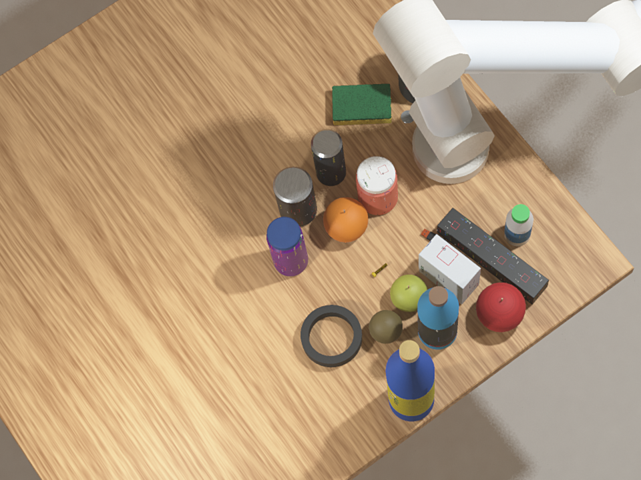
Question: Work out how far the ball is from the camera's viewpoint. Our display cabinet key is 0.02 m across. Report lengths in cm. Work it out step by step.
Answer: Real span ≈ 5.4 cm
Edge pixels: (369, 327), (402, 327)
Span in the image = 402 - 369 = 33 px
Focal length ≈ 1470 px
Distance = focal length * real span / span in the image = 1470 * 5.4 / 33 = 240.5 cm
